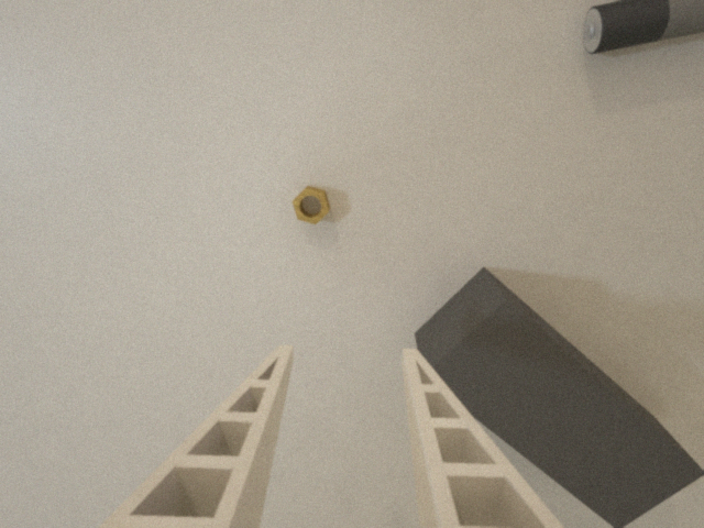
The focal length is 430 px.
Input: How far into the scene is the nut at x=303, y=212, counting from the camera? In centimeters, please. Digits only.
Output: 16.9
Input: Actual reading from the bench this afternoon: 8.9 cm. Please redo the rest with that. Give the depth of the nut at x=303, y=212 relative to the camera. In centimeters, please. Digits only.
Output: 8.9
